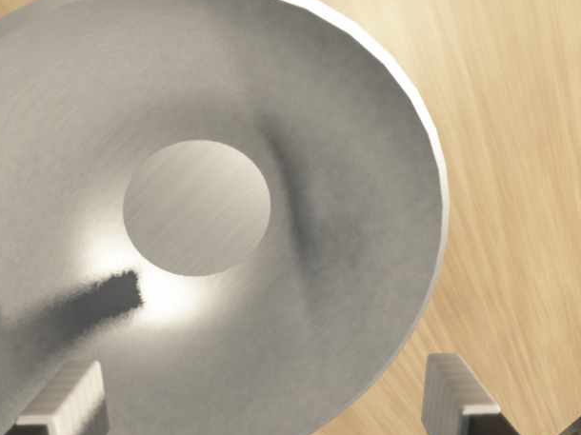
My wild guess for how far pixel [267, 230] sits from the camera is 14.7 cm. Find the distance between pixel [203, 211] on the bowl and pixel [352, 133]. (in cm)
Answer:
7.9 cm.
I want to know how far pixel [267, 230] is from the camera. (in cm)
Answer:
19.7 cm.
